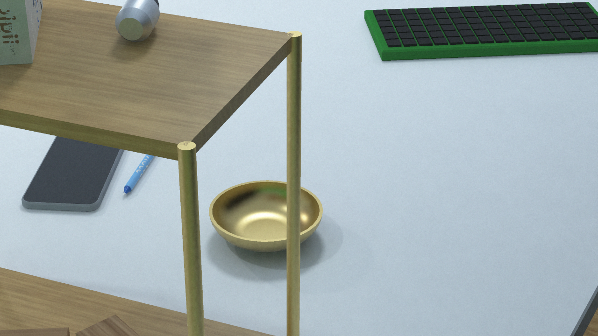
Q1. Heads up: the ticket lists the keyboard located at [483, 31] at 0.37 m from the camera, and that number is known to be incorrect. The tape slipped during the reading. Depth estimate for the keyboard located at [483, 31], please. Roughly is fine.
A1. 1.37 m

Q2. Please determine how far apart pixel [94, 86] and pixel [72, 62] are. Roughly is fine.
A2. 0.04 m

